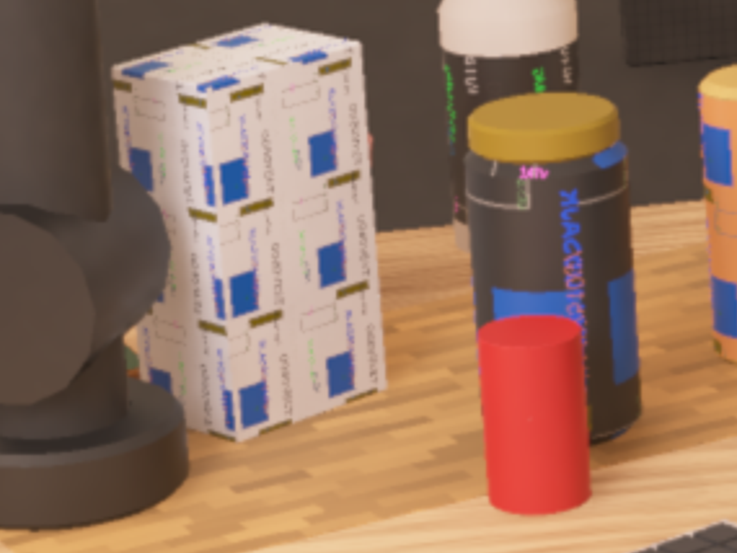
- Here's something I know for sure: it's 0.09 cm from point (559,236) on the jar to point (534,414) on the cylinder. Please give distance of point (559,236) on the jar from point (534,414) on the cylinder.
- That 0.09 cm doesn't fit this picture. I'd estimate 0.09 m.
